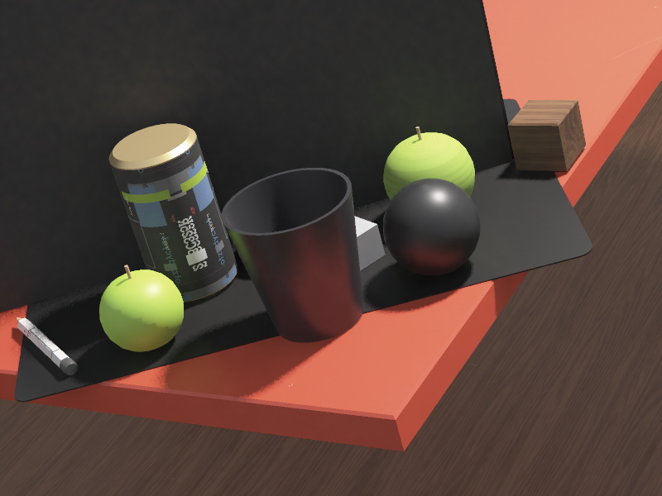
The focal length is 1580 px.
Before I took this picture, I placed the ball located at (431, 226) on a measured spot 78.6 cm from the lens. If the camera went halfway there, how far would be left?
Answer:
39.3 cm
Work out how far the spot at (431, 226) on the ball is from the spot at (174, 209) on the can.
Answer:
roughly 13.8 cm
